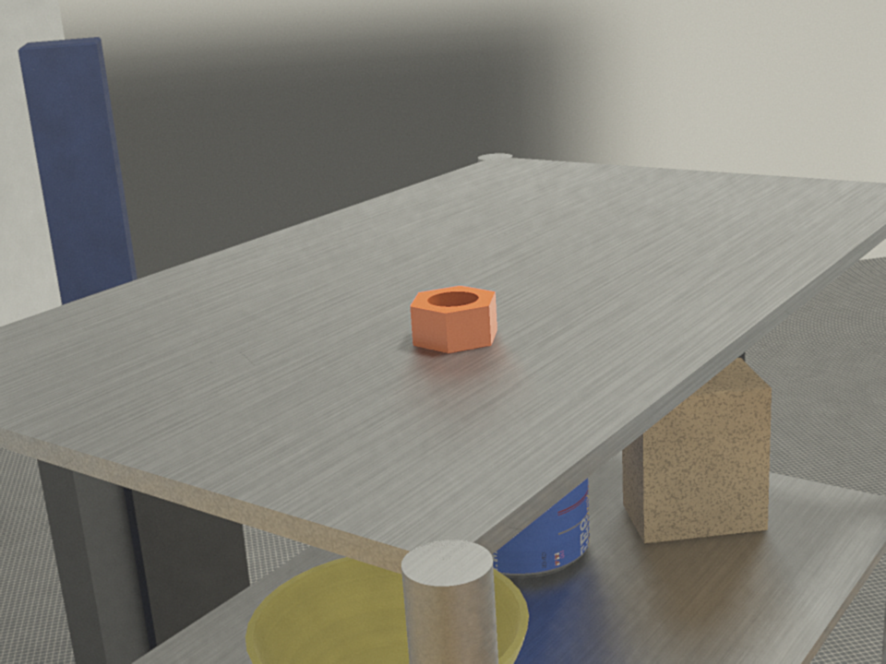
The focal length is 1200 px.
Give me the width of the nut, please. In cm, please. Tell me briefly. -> Probably around 2.7 cm.
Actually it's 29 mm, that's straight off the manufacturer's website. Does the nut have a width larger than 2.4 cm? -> Yes
